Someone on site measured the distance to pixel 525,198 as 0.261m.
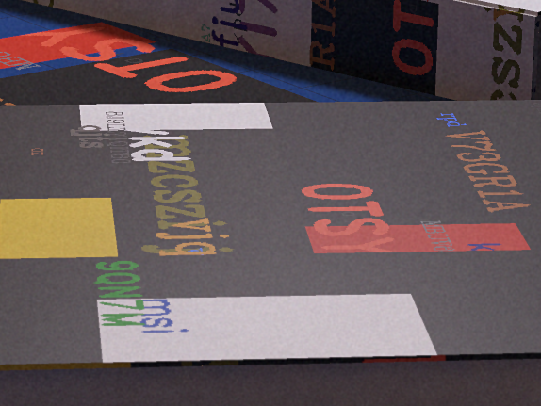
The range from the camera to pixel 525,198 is 0.261m.
